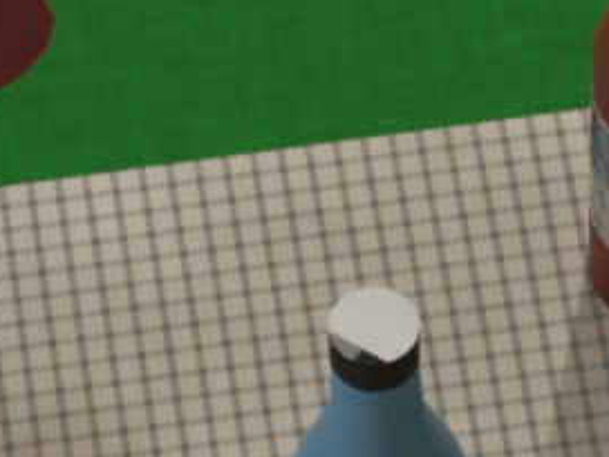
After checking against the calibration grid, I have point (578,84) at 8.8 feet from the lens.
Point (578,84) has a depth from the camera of 8.8 feet.
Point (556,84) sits 8.8 feet from the camera.
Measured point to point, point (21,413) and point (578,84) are 3 feet apart.
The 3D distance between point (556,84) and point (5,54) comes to 3.7 feet.
